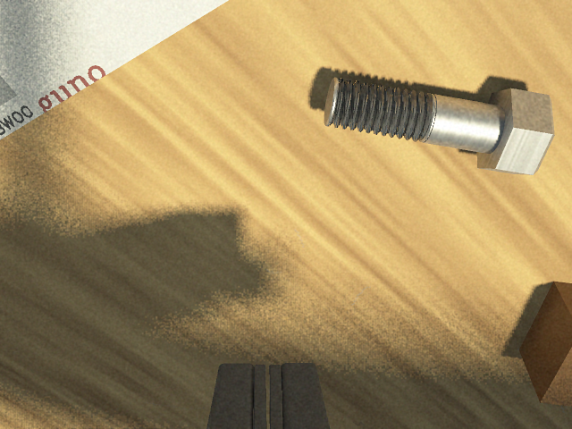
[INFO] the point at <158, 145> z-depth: 16.9 cm
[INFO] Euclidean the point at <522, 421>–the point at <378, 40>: 15.2 cm
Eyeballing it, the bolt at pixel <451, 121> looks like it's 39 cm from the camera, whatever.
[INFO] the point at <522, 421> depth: 23.1 cm
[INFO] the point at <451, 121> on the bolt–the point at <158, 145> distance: 7.5 cm
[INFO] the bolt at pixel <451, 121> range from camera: 14.8 cm
